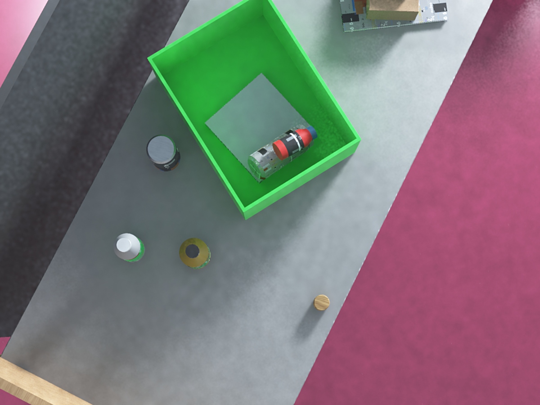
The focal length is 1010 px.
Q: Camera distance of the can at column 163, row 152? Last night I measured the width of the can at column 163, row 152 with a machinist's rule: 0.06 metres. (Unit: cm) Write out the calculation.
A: Physical size = 6.0 cm (as stated)
Endpoints: (151, 160), (175, 145)
Apparent size = √((175 − 151)² + (160 − 145)²) = 28 px
Distance = focal length × physical size / apparent size = 1010 × 6.0 / 28 = 216.4 cm
